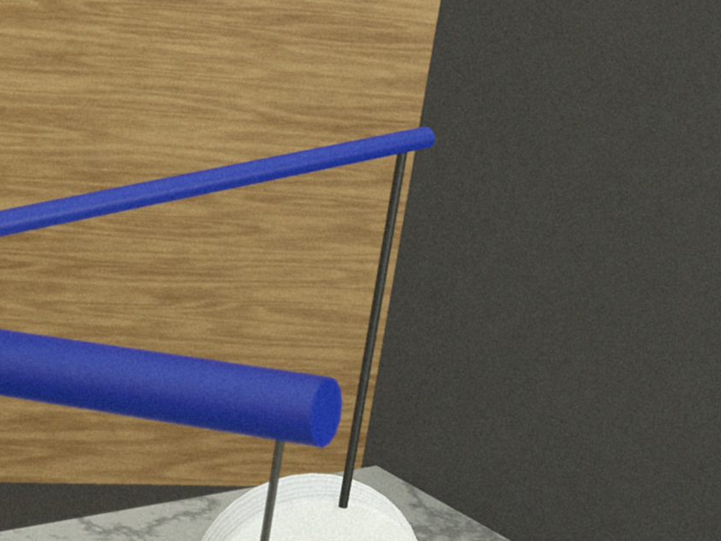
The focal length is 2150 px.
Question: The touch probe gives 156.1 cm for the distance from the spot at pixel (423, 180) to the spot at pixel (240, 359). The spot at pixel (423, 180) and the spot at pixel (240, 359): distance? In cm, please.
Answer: 156.1 cm.

